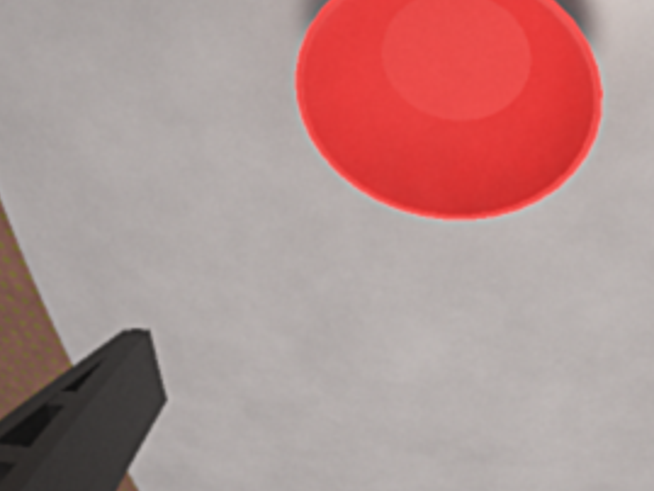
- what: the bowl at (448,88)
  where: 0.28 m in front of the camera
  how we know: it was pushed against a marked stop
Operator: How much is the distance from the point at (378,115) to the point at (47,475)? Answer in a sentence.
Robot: It comes to 0.233 m.
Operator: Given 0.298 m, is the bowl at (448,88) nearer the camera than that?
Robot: Yep
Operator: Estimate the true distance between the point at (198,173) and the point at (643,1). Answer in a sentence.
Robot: I get 0.202 m.
